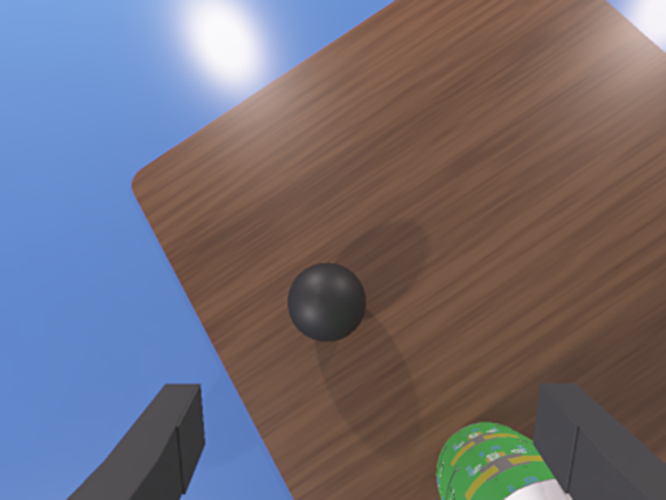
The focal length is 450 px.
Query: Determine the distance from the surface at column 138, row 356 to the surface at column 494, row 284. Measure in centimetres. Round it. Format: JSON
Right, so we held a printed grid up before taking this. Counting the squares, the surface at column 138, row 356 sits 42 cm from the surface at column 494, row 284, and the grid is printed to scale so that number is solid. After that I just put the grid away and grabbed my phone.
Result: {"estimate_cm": 42}
